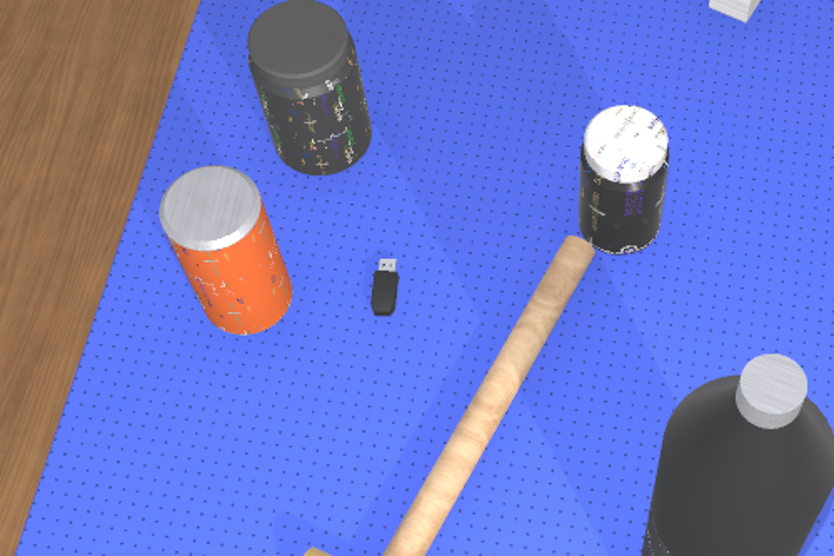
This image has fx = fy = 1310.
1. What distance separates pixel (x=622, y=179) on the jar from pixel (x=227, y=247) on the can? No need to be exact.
About 0.27 metres.
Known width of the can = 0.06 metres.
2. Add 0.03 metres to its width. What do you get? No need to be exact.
That comes to 0.09 metres.
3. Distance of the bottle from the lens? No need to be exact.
0.6 metres from the camera.
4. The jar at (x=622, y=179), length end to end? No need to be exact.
It's 0.11 metres long.
